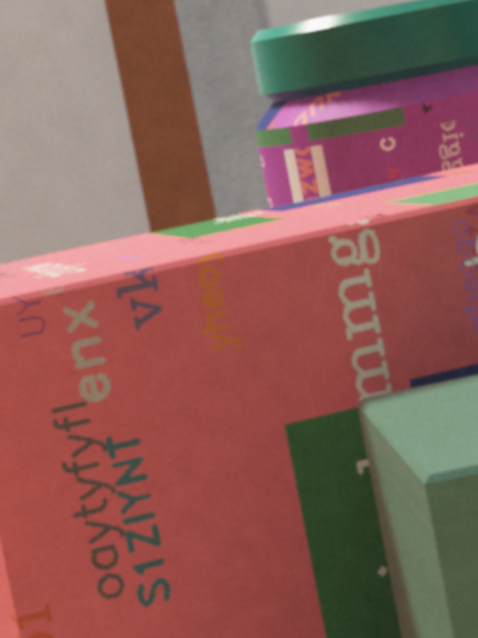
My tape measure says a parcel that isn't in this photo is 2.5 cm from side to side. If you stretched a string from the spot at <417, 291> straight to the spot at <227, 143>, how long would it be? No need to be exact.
236 cm.
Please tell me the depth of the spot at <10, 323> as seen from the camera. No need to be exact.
32 cm.
